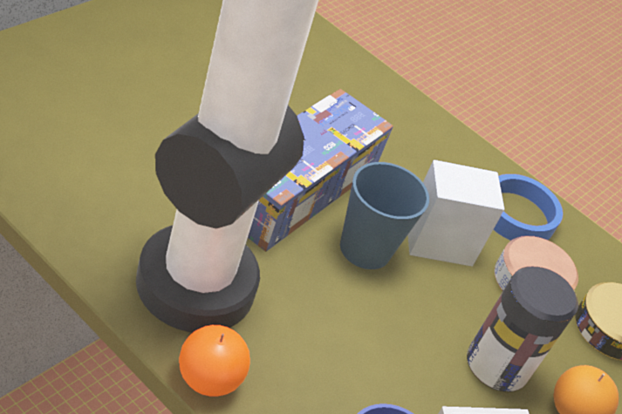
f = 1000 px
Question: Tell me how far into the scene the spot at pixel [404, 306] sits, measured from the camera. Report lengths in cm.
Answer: 104.1 centimetres

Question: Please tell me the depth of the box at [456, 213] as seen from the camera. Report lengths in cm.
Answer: 105 centimetres

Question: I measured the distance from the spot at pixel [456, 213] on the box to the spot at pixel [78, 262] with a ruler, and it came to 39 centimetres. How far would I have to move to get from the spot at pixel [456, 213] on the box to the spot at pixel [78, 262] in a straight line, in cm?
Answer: 39 centimetres

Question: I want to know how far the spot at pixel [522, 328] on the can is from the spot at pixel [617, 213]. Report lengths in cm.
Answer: 176 centimetres

